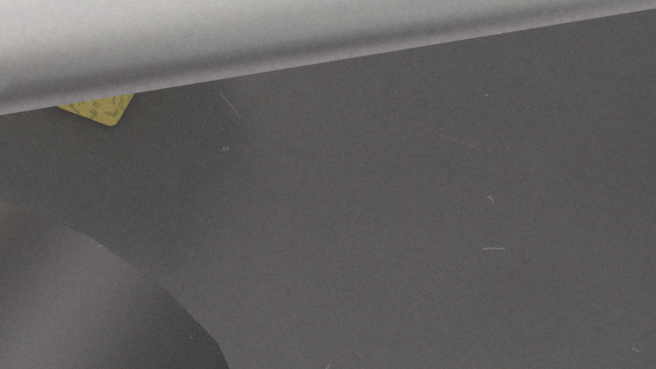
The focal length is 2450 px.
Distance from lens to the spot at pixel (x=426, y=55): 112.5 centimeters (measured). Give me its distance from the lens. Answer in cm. 112.5 centimeters
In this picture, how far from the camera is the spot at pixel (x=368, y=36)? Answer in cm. 72.1 centimeters
